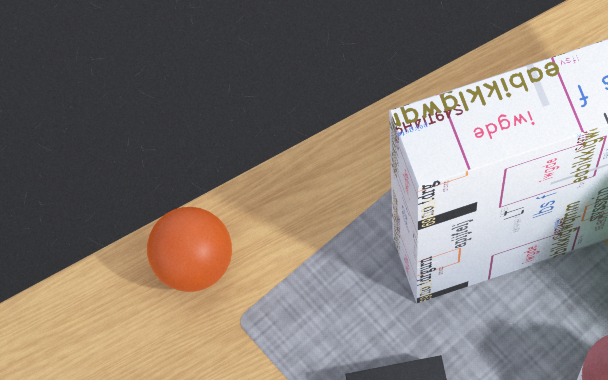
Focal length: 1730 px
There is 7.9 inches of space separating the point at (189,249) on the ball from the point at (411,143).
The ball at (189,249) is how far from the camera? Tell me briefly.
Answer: The ball at (189,249) sits 38.9 inches from the camera.
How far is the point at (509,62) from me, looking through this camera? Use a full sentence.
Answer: Relative to the camera, the point at (509,62) sits at a depth of 42.1 inches.
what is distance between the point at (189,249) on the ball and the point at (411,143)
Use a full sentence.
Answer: Between the point at (189,249) on the ball and the point at (411,143), the distance is 7.9 inches.
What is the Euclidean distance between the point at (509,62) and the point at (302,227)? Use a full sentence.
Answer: Between the point at (509,62) and the point at (302,227), the distance is 6.5 inches.
